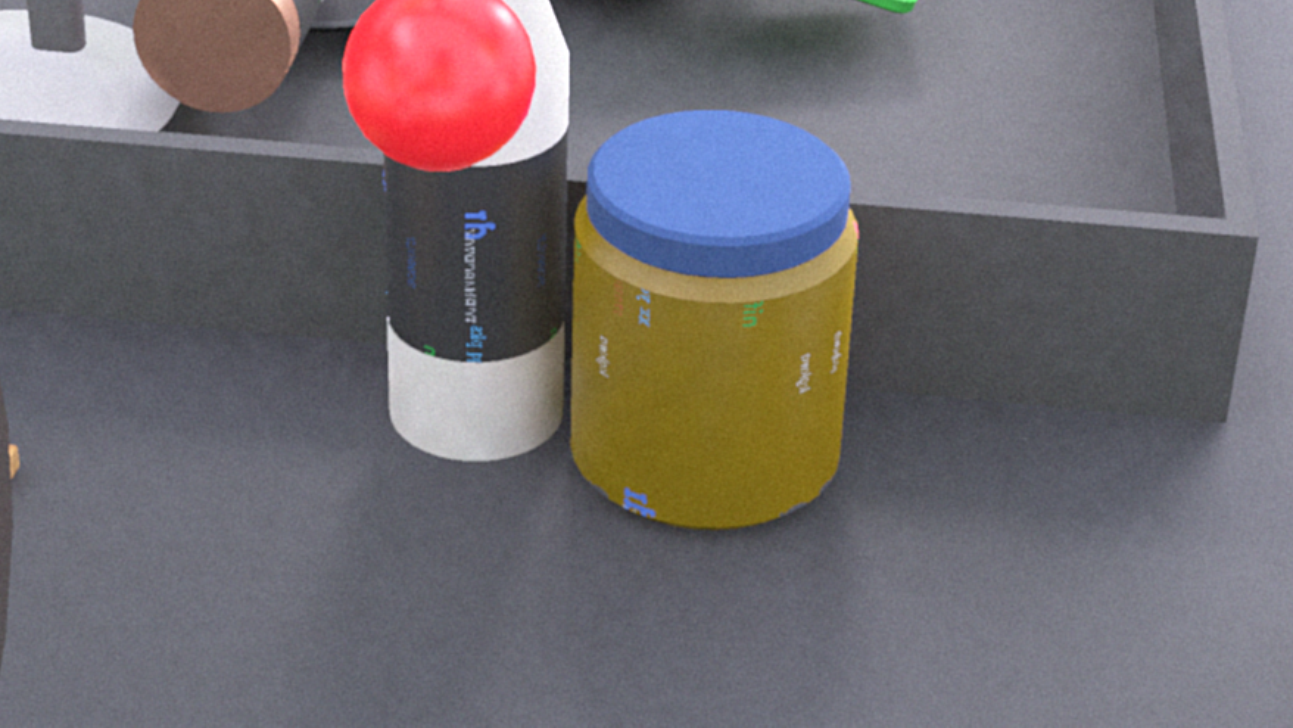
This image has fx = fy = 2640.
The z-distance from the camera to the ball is 654 mm.
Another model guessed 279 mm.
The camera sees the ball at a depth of 654 mm.
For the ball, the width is 48 mm.
